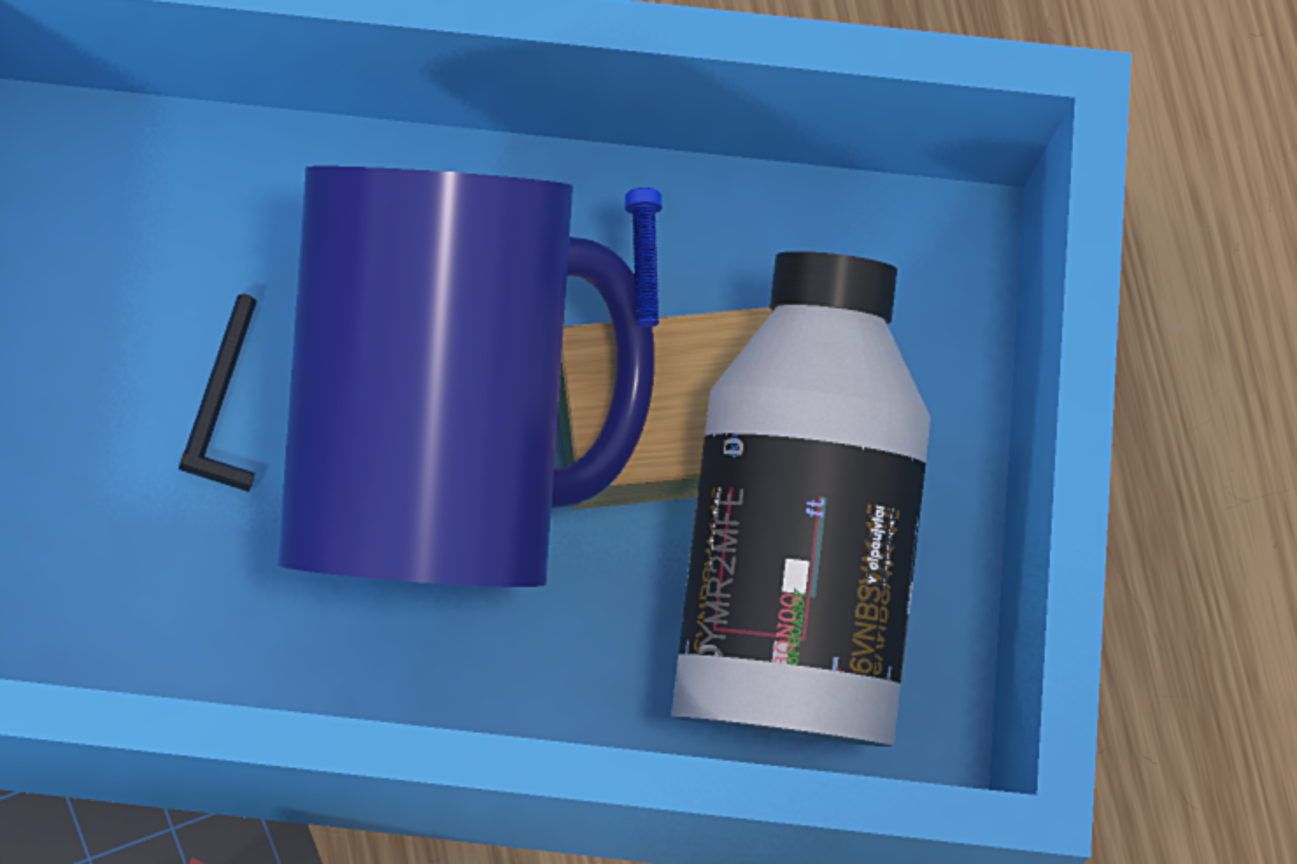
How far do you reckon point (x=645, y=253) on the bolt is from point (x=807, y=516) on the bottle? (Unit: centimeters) 8.5 cm.
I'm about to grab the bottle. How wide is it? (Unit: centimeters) 5.3 cm.
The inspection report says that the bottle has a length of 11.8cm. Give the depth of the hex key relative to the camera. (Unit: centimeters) 113.4 cm.
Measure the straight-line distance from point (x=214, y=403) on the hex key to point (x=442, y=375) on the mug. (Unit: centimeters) 10.7 cm.
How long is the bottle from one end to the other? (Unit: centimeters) 11.8 cm.
